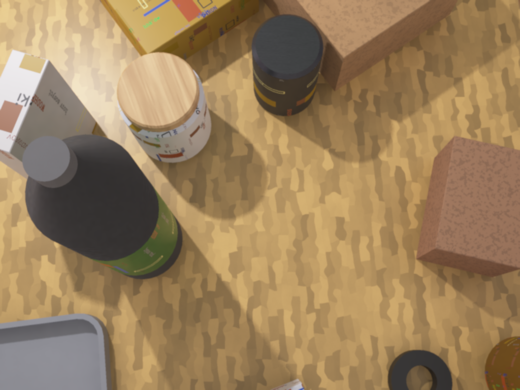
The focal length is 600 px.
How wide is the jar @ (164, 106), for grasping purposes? ~8.6 cm.
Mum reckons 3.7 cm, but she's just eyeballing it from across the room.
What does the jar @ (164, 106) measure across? ~8.6 cm.
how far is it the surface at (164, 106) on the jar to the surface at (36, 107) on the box ~12 cm.
